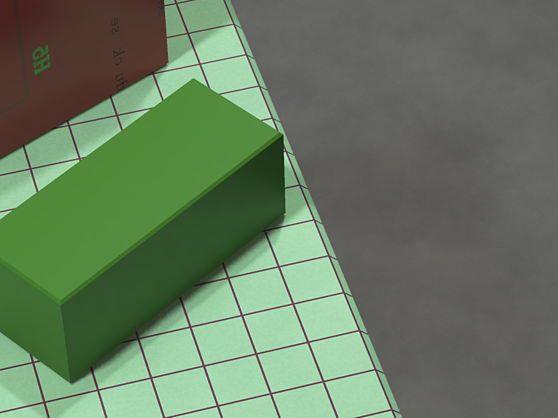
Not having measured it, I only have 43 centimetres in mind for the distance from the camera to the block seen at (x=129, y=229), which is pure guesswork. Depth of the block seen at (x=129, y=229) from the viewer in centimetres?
The block seen at (x=129, y=229) sits 55.9 centimetres from the camera.
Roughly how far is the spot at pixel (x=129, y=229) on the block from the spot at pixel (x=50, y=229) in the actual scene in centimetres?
Measured point to point, the spot at pixel (x=129, y=229) on the block and the spot at pixel (x=50, y=229) are 1.8 centimetres apart.
